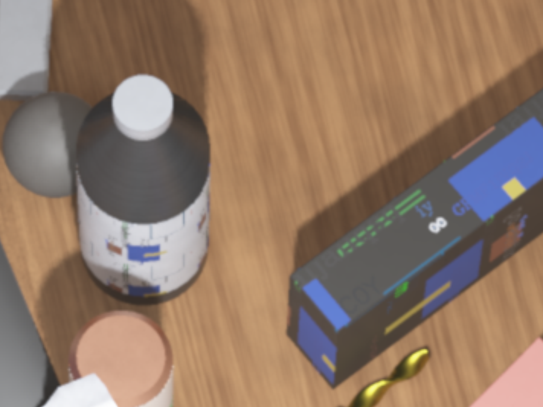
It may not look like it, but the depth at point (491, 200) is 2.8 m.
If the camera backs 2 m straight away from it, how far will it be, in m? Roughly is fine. 4.8
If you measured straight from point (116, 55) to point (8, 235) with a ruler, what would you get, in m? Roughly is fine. 0.1
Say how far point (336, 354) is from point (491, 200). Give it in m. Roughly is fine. 0.1
